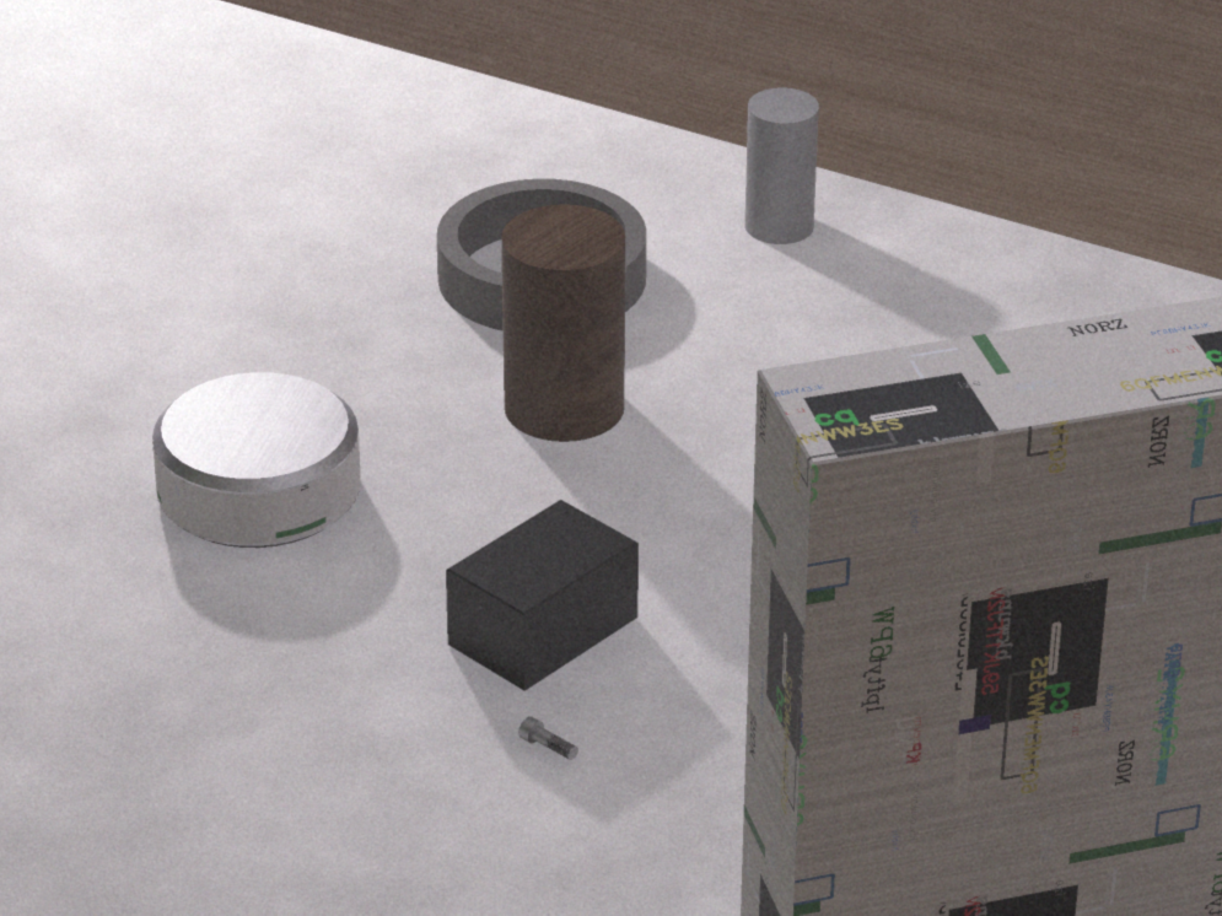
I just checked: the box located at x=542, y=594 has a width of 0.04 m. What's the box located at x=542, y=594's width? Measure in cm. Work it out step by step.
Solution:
True span = 4.0 cm, as given
There's nothing to calculate: the width is 4.0 cm.
